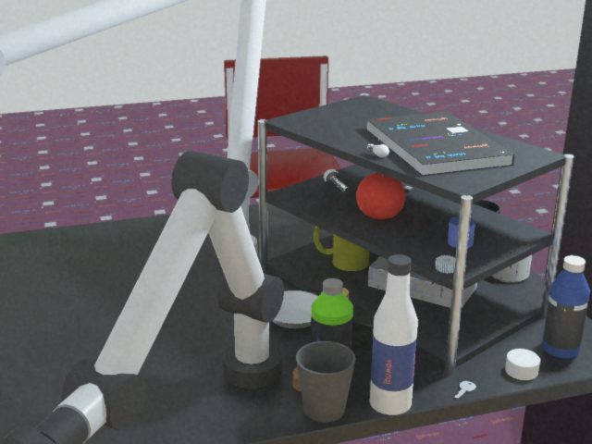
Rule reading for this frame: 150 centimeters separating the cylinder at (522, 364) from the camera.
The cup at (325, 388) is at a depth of 135.7 centimeters.
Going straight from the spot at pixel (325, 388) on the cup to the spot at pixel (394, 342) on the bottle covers 13.3 centimeters.
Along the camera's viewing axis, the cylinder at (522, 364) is 150 centimeters out.
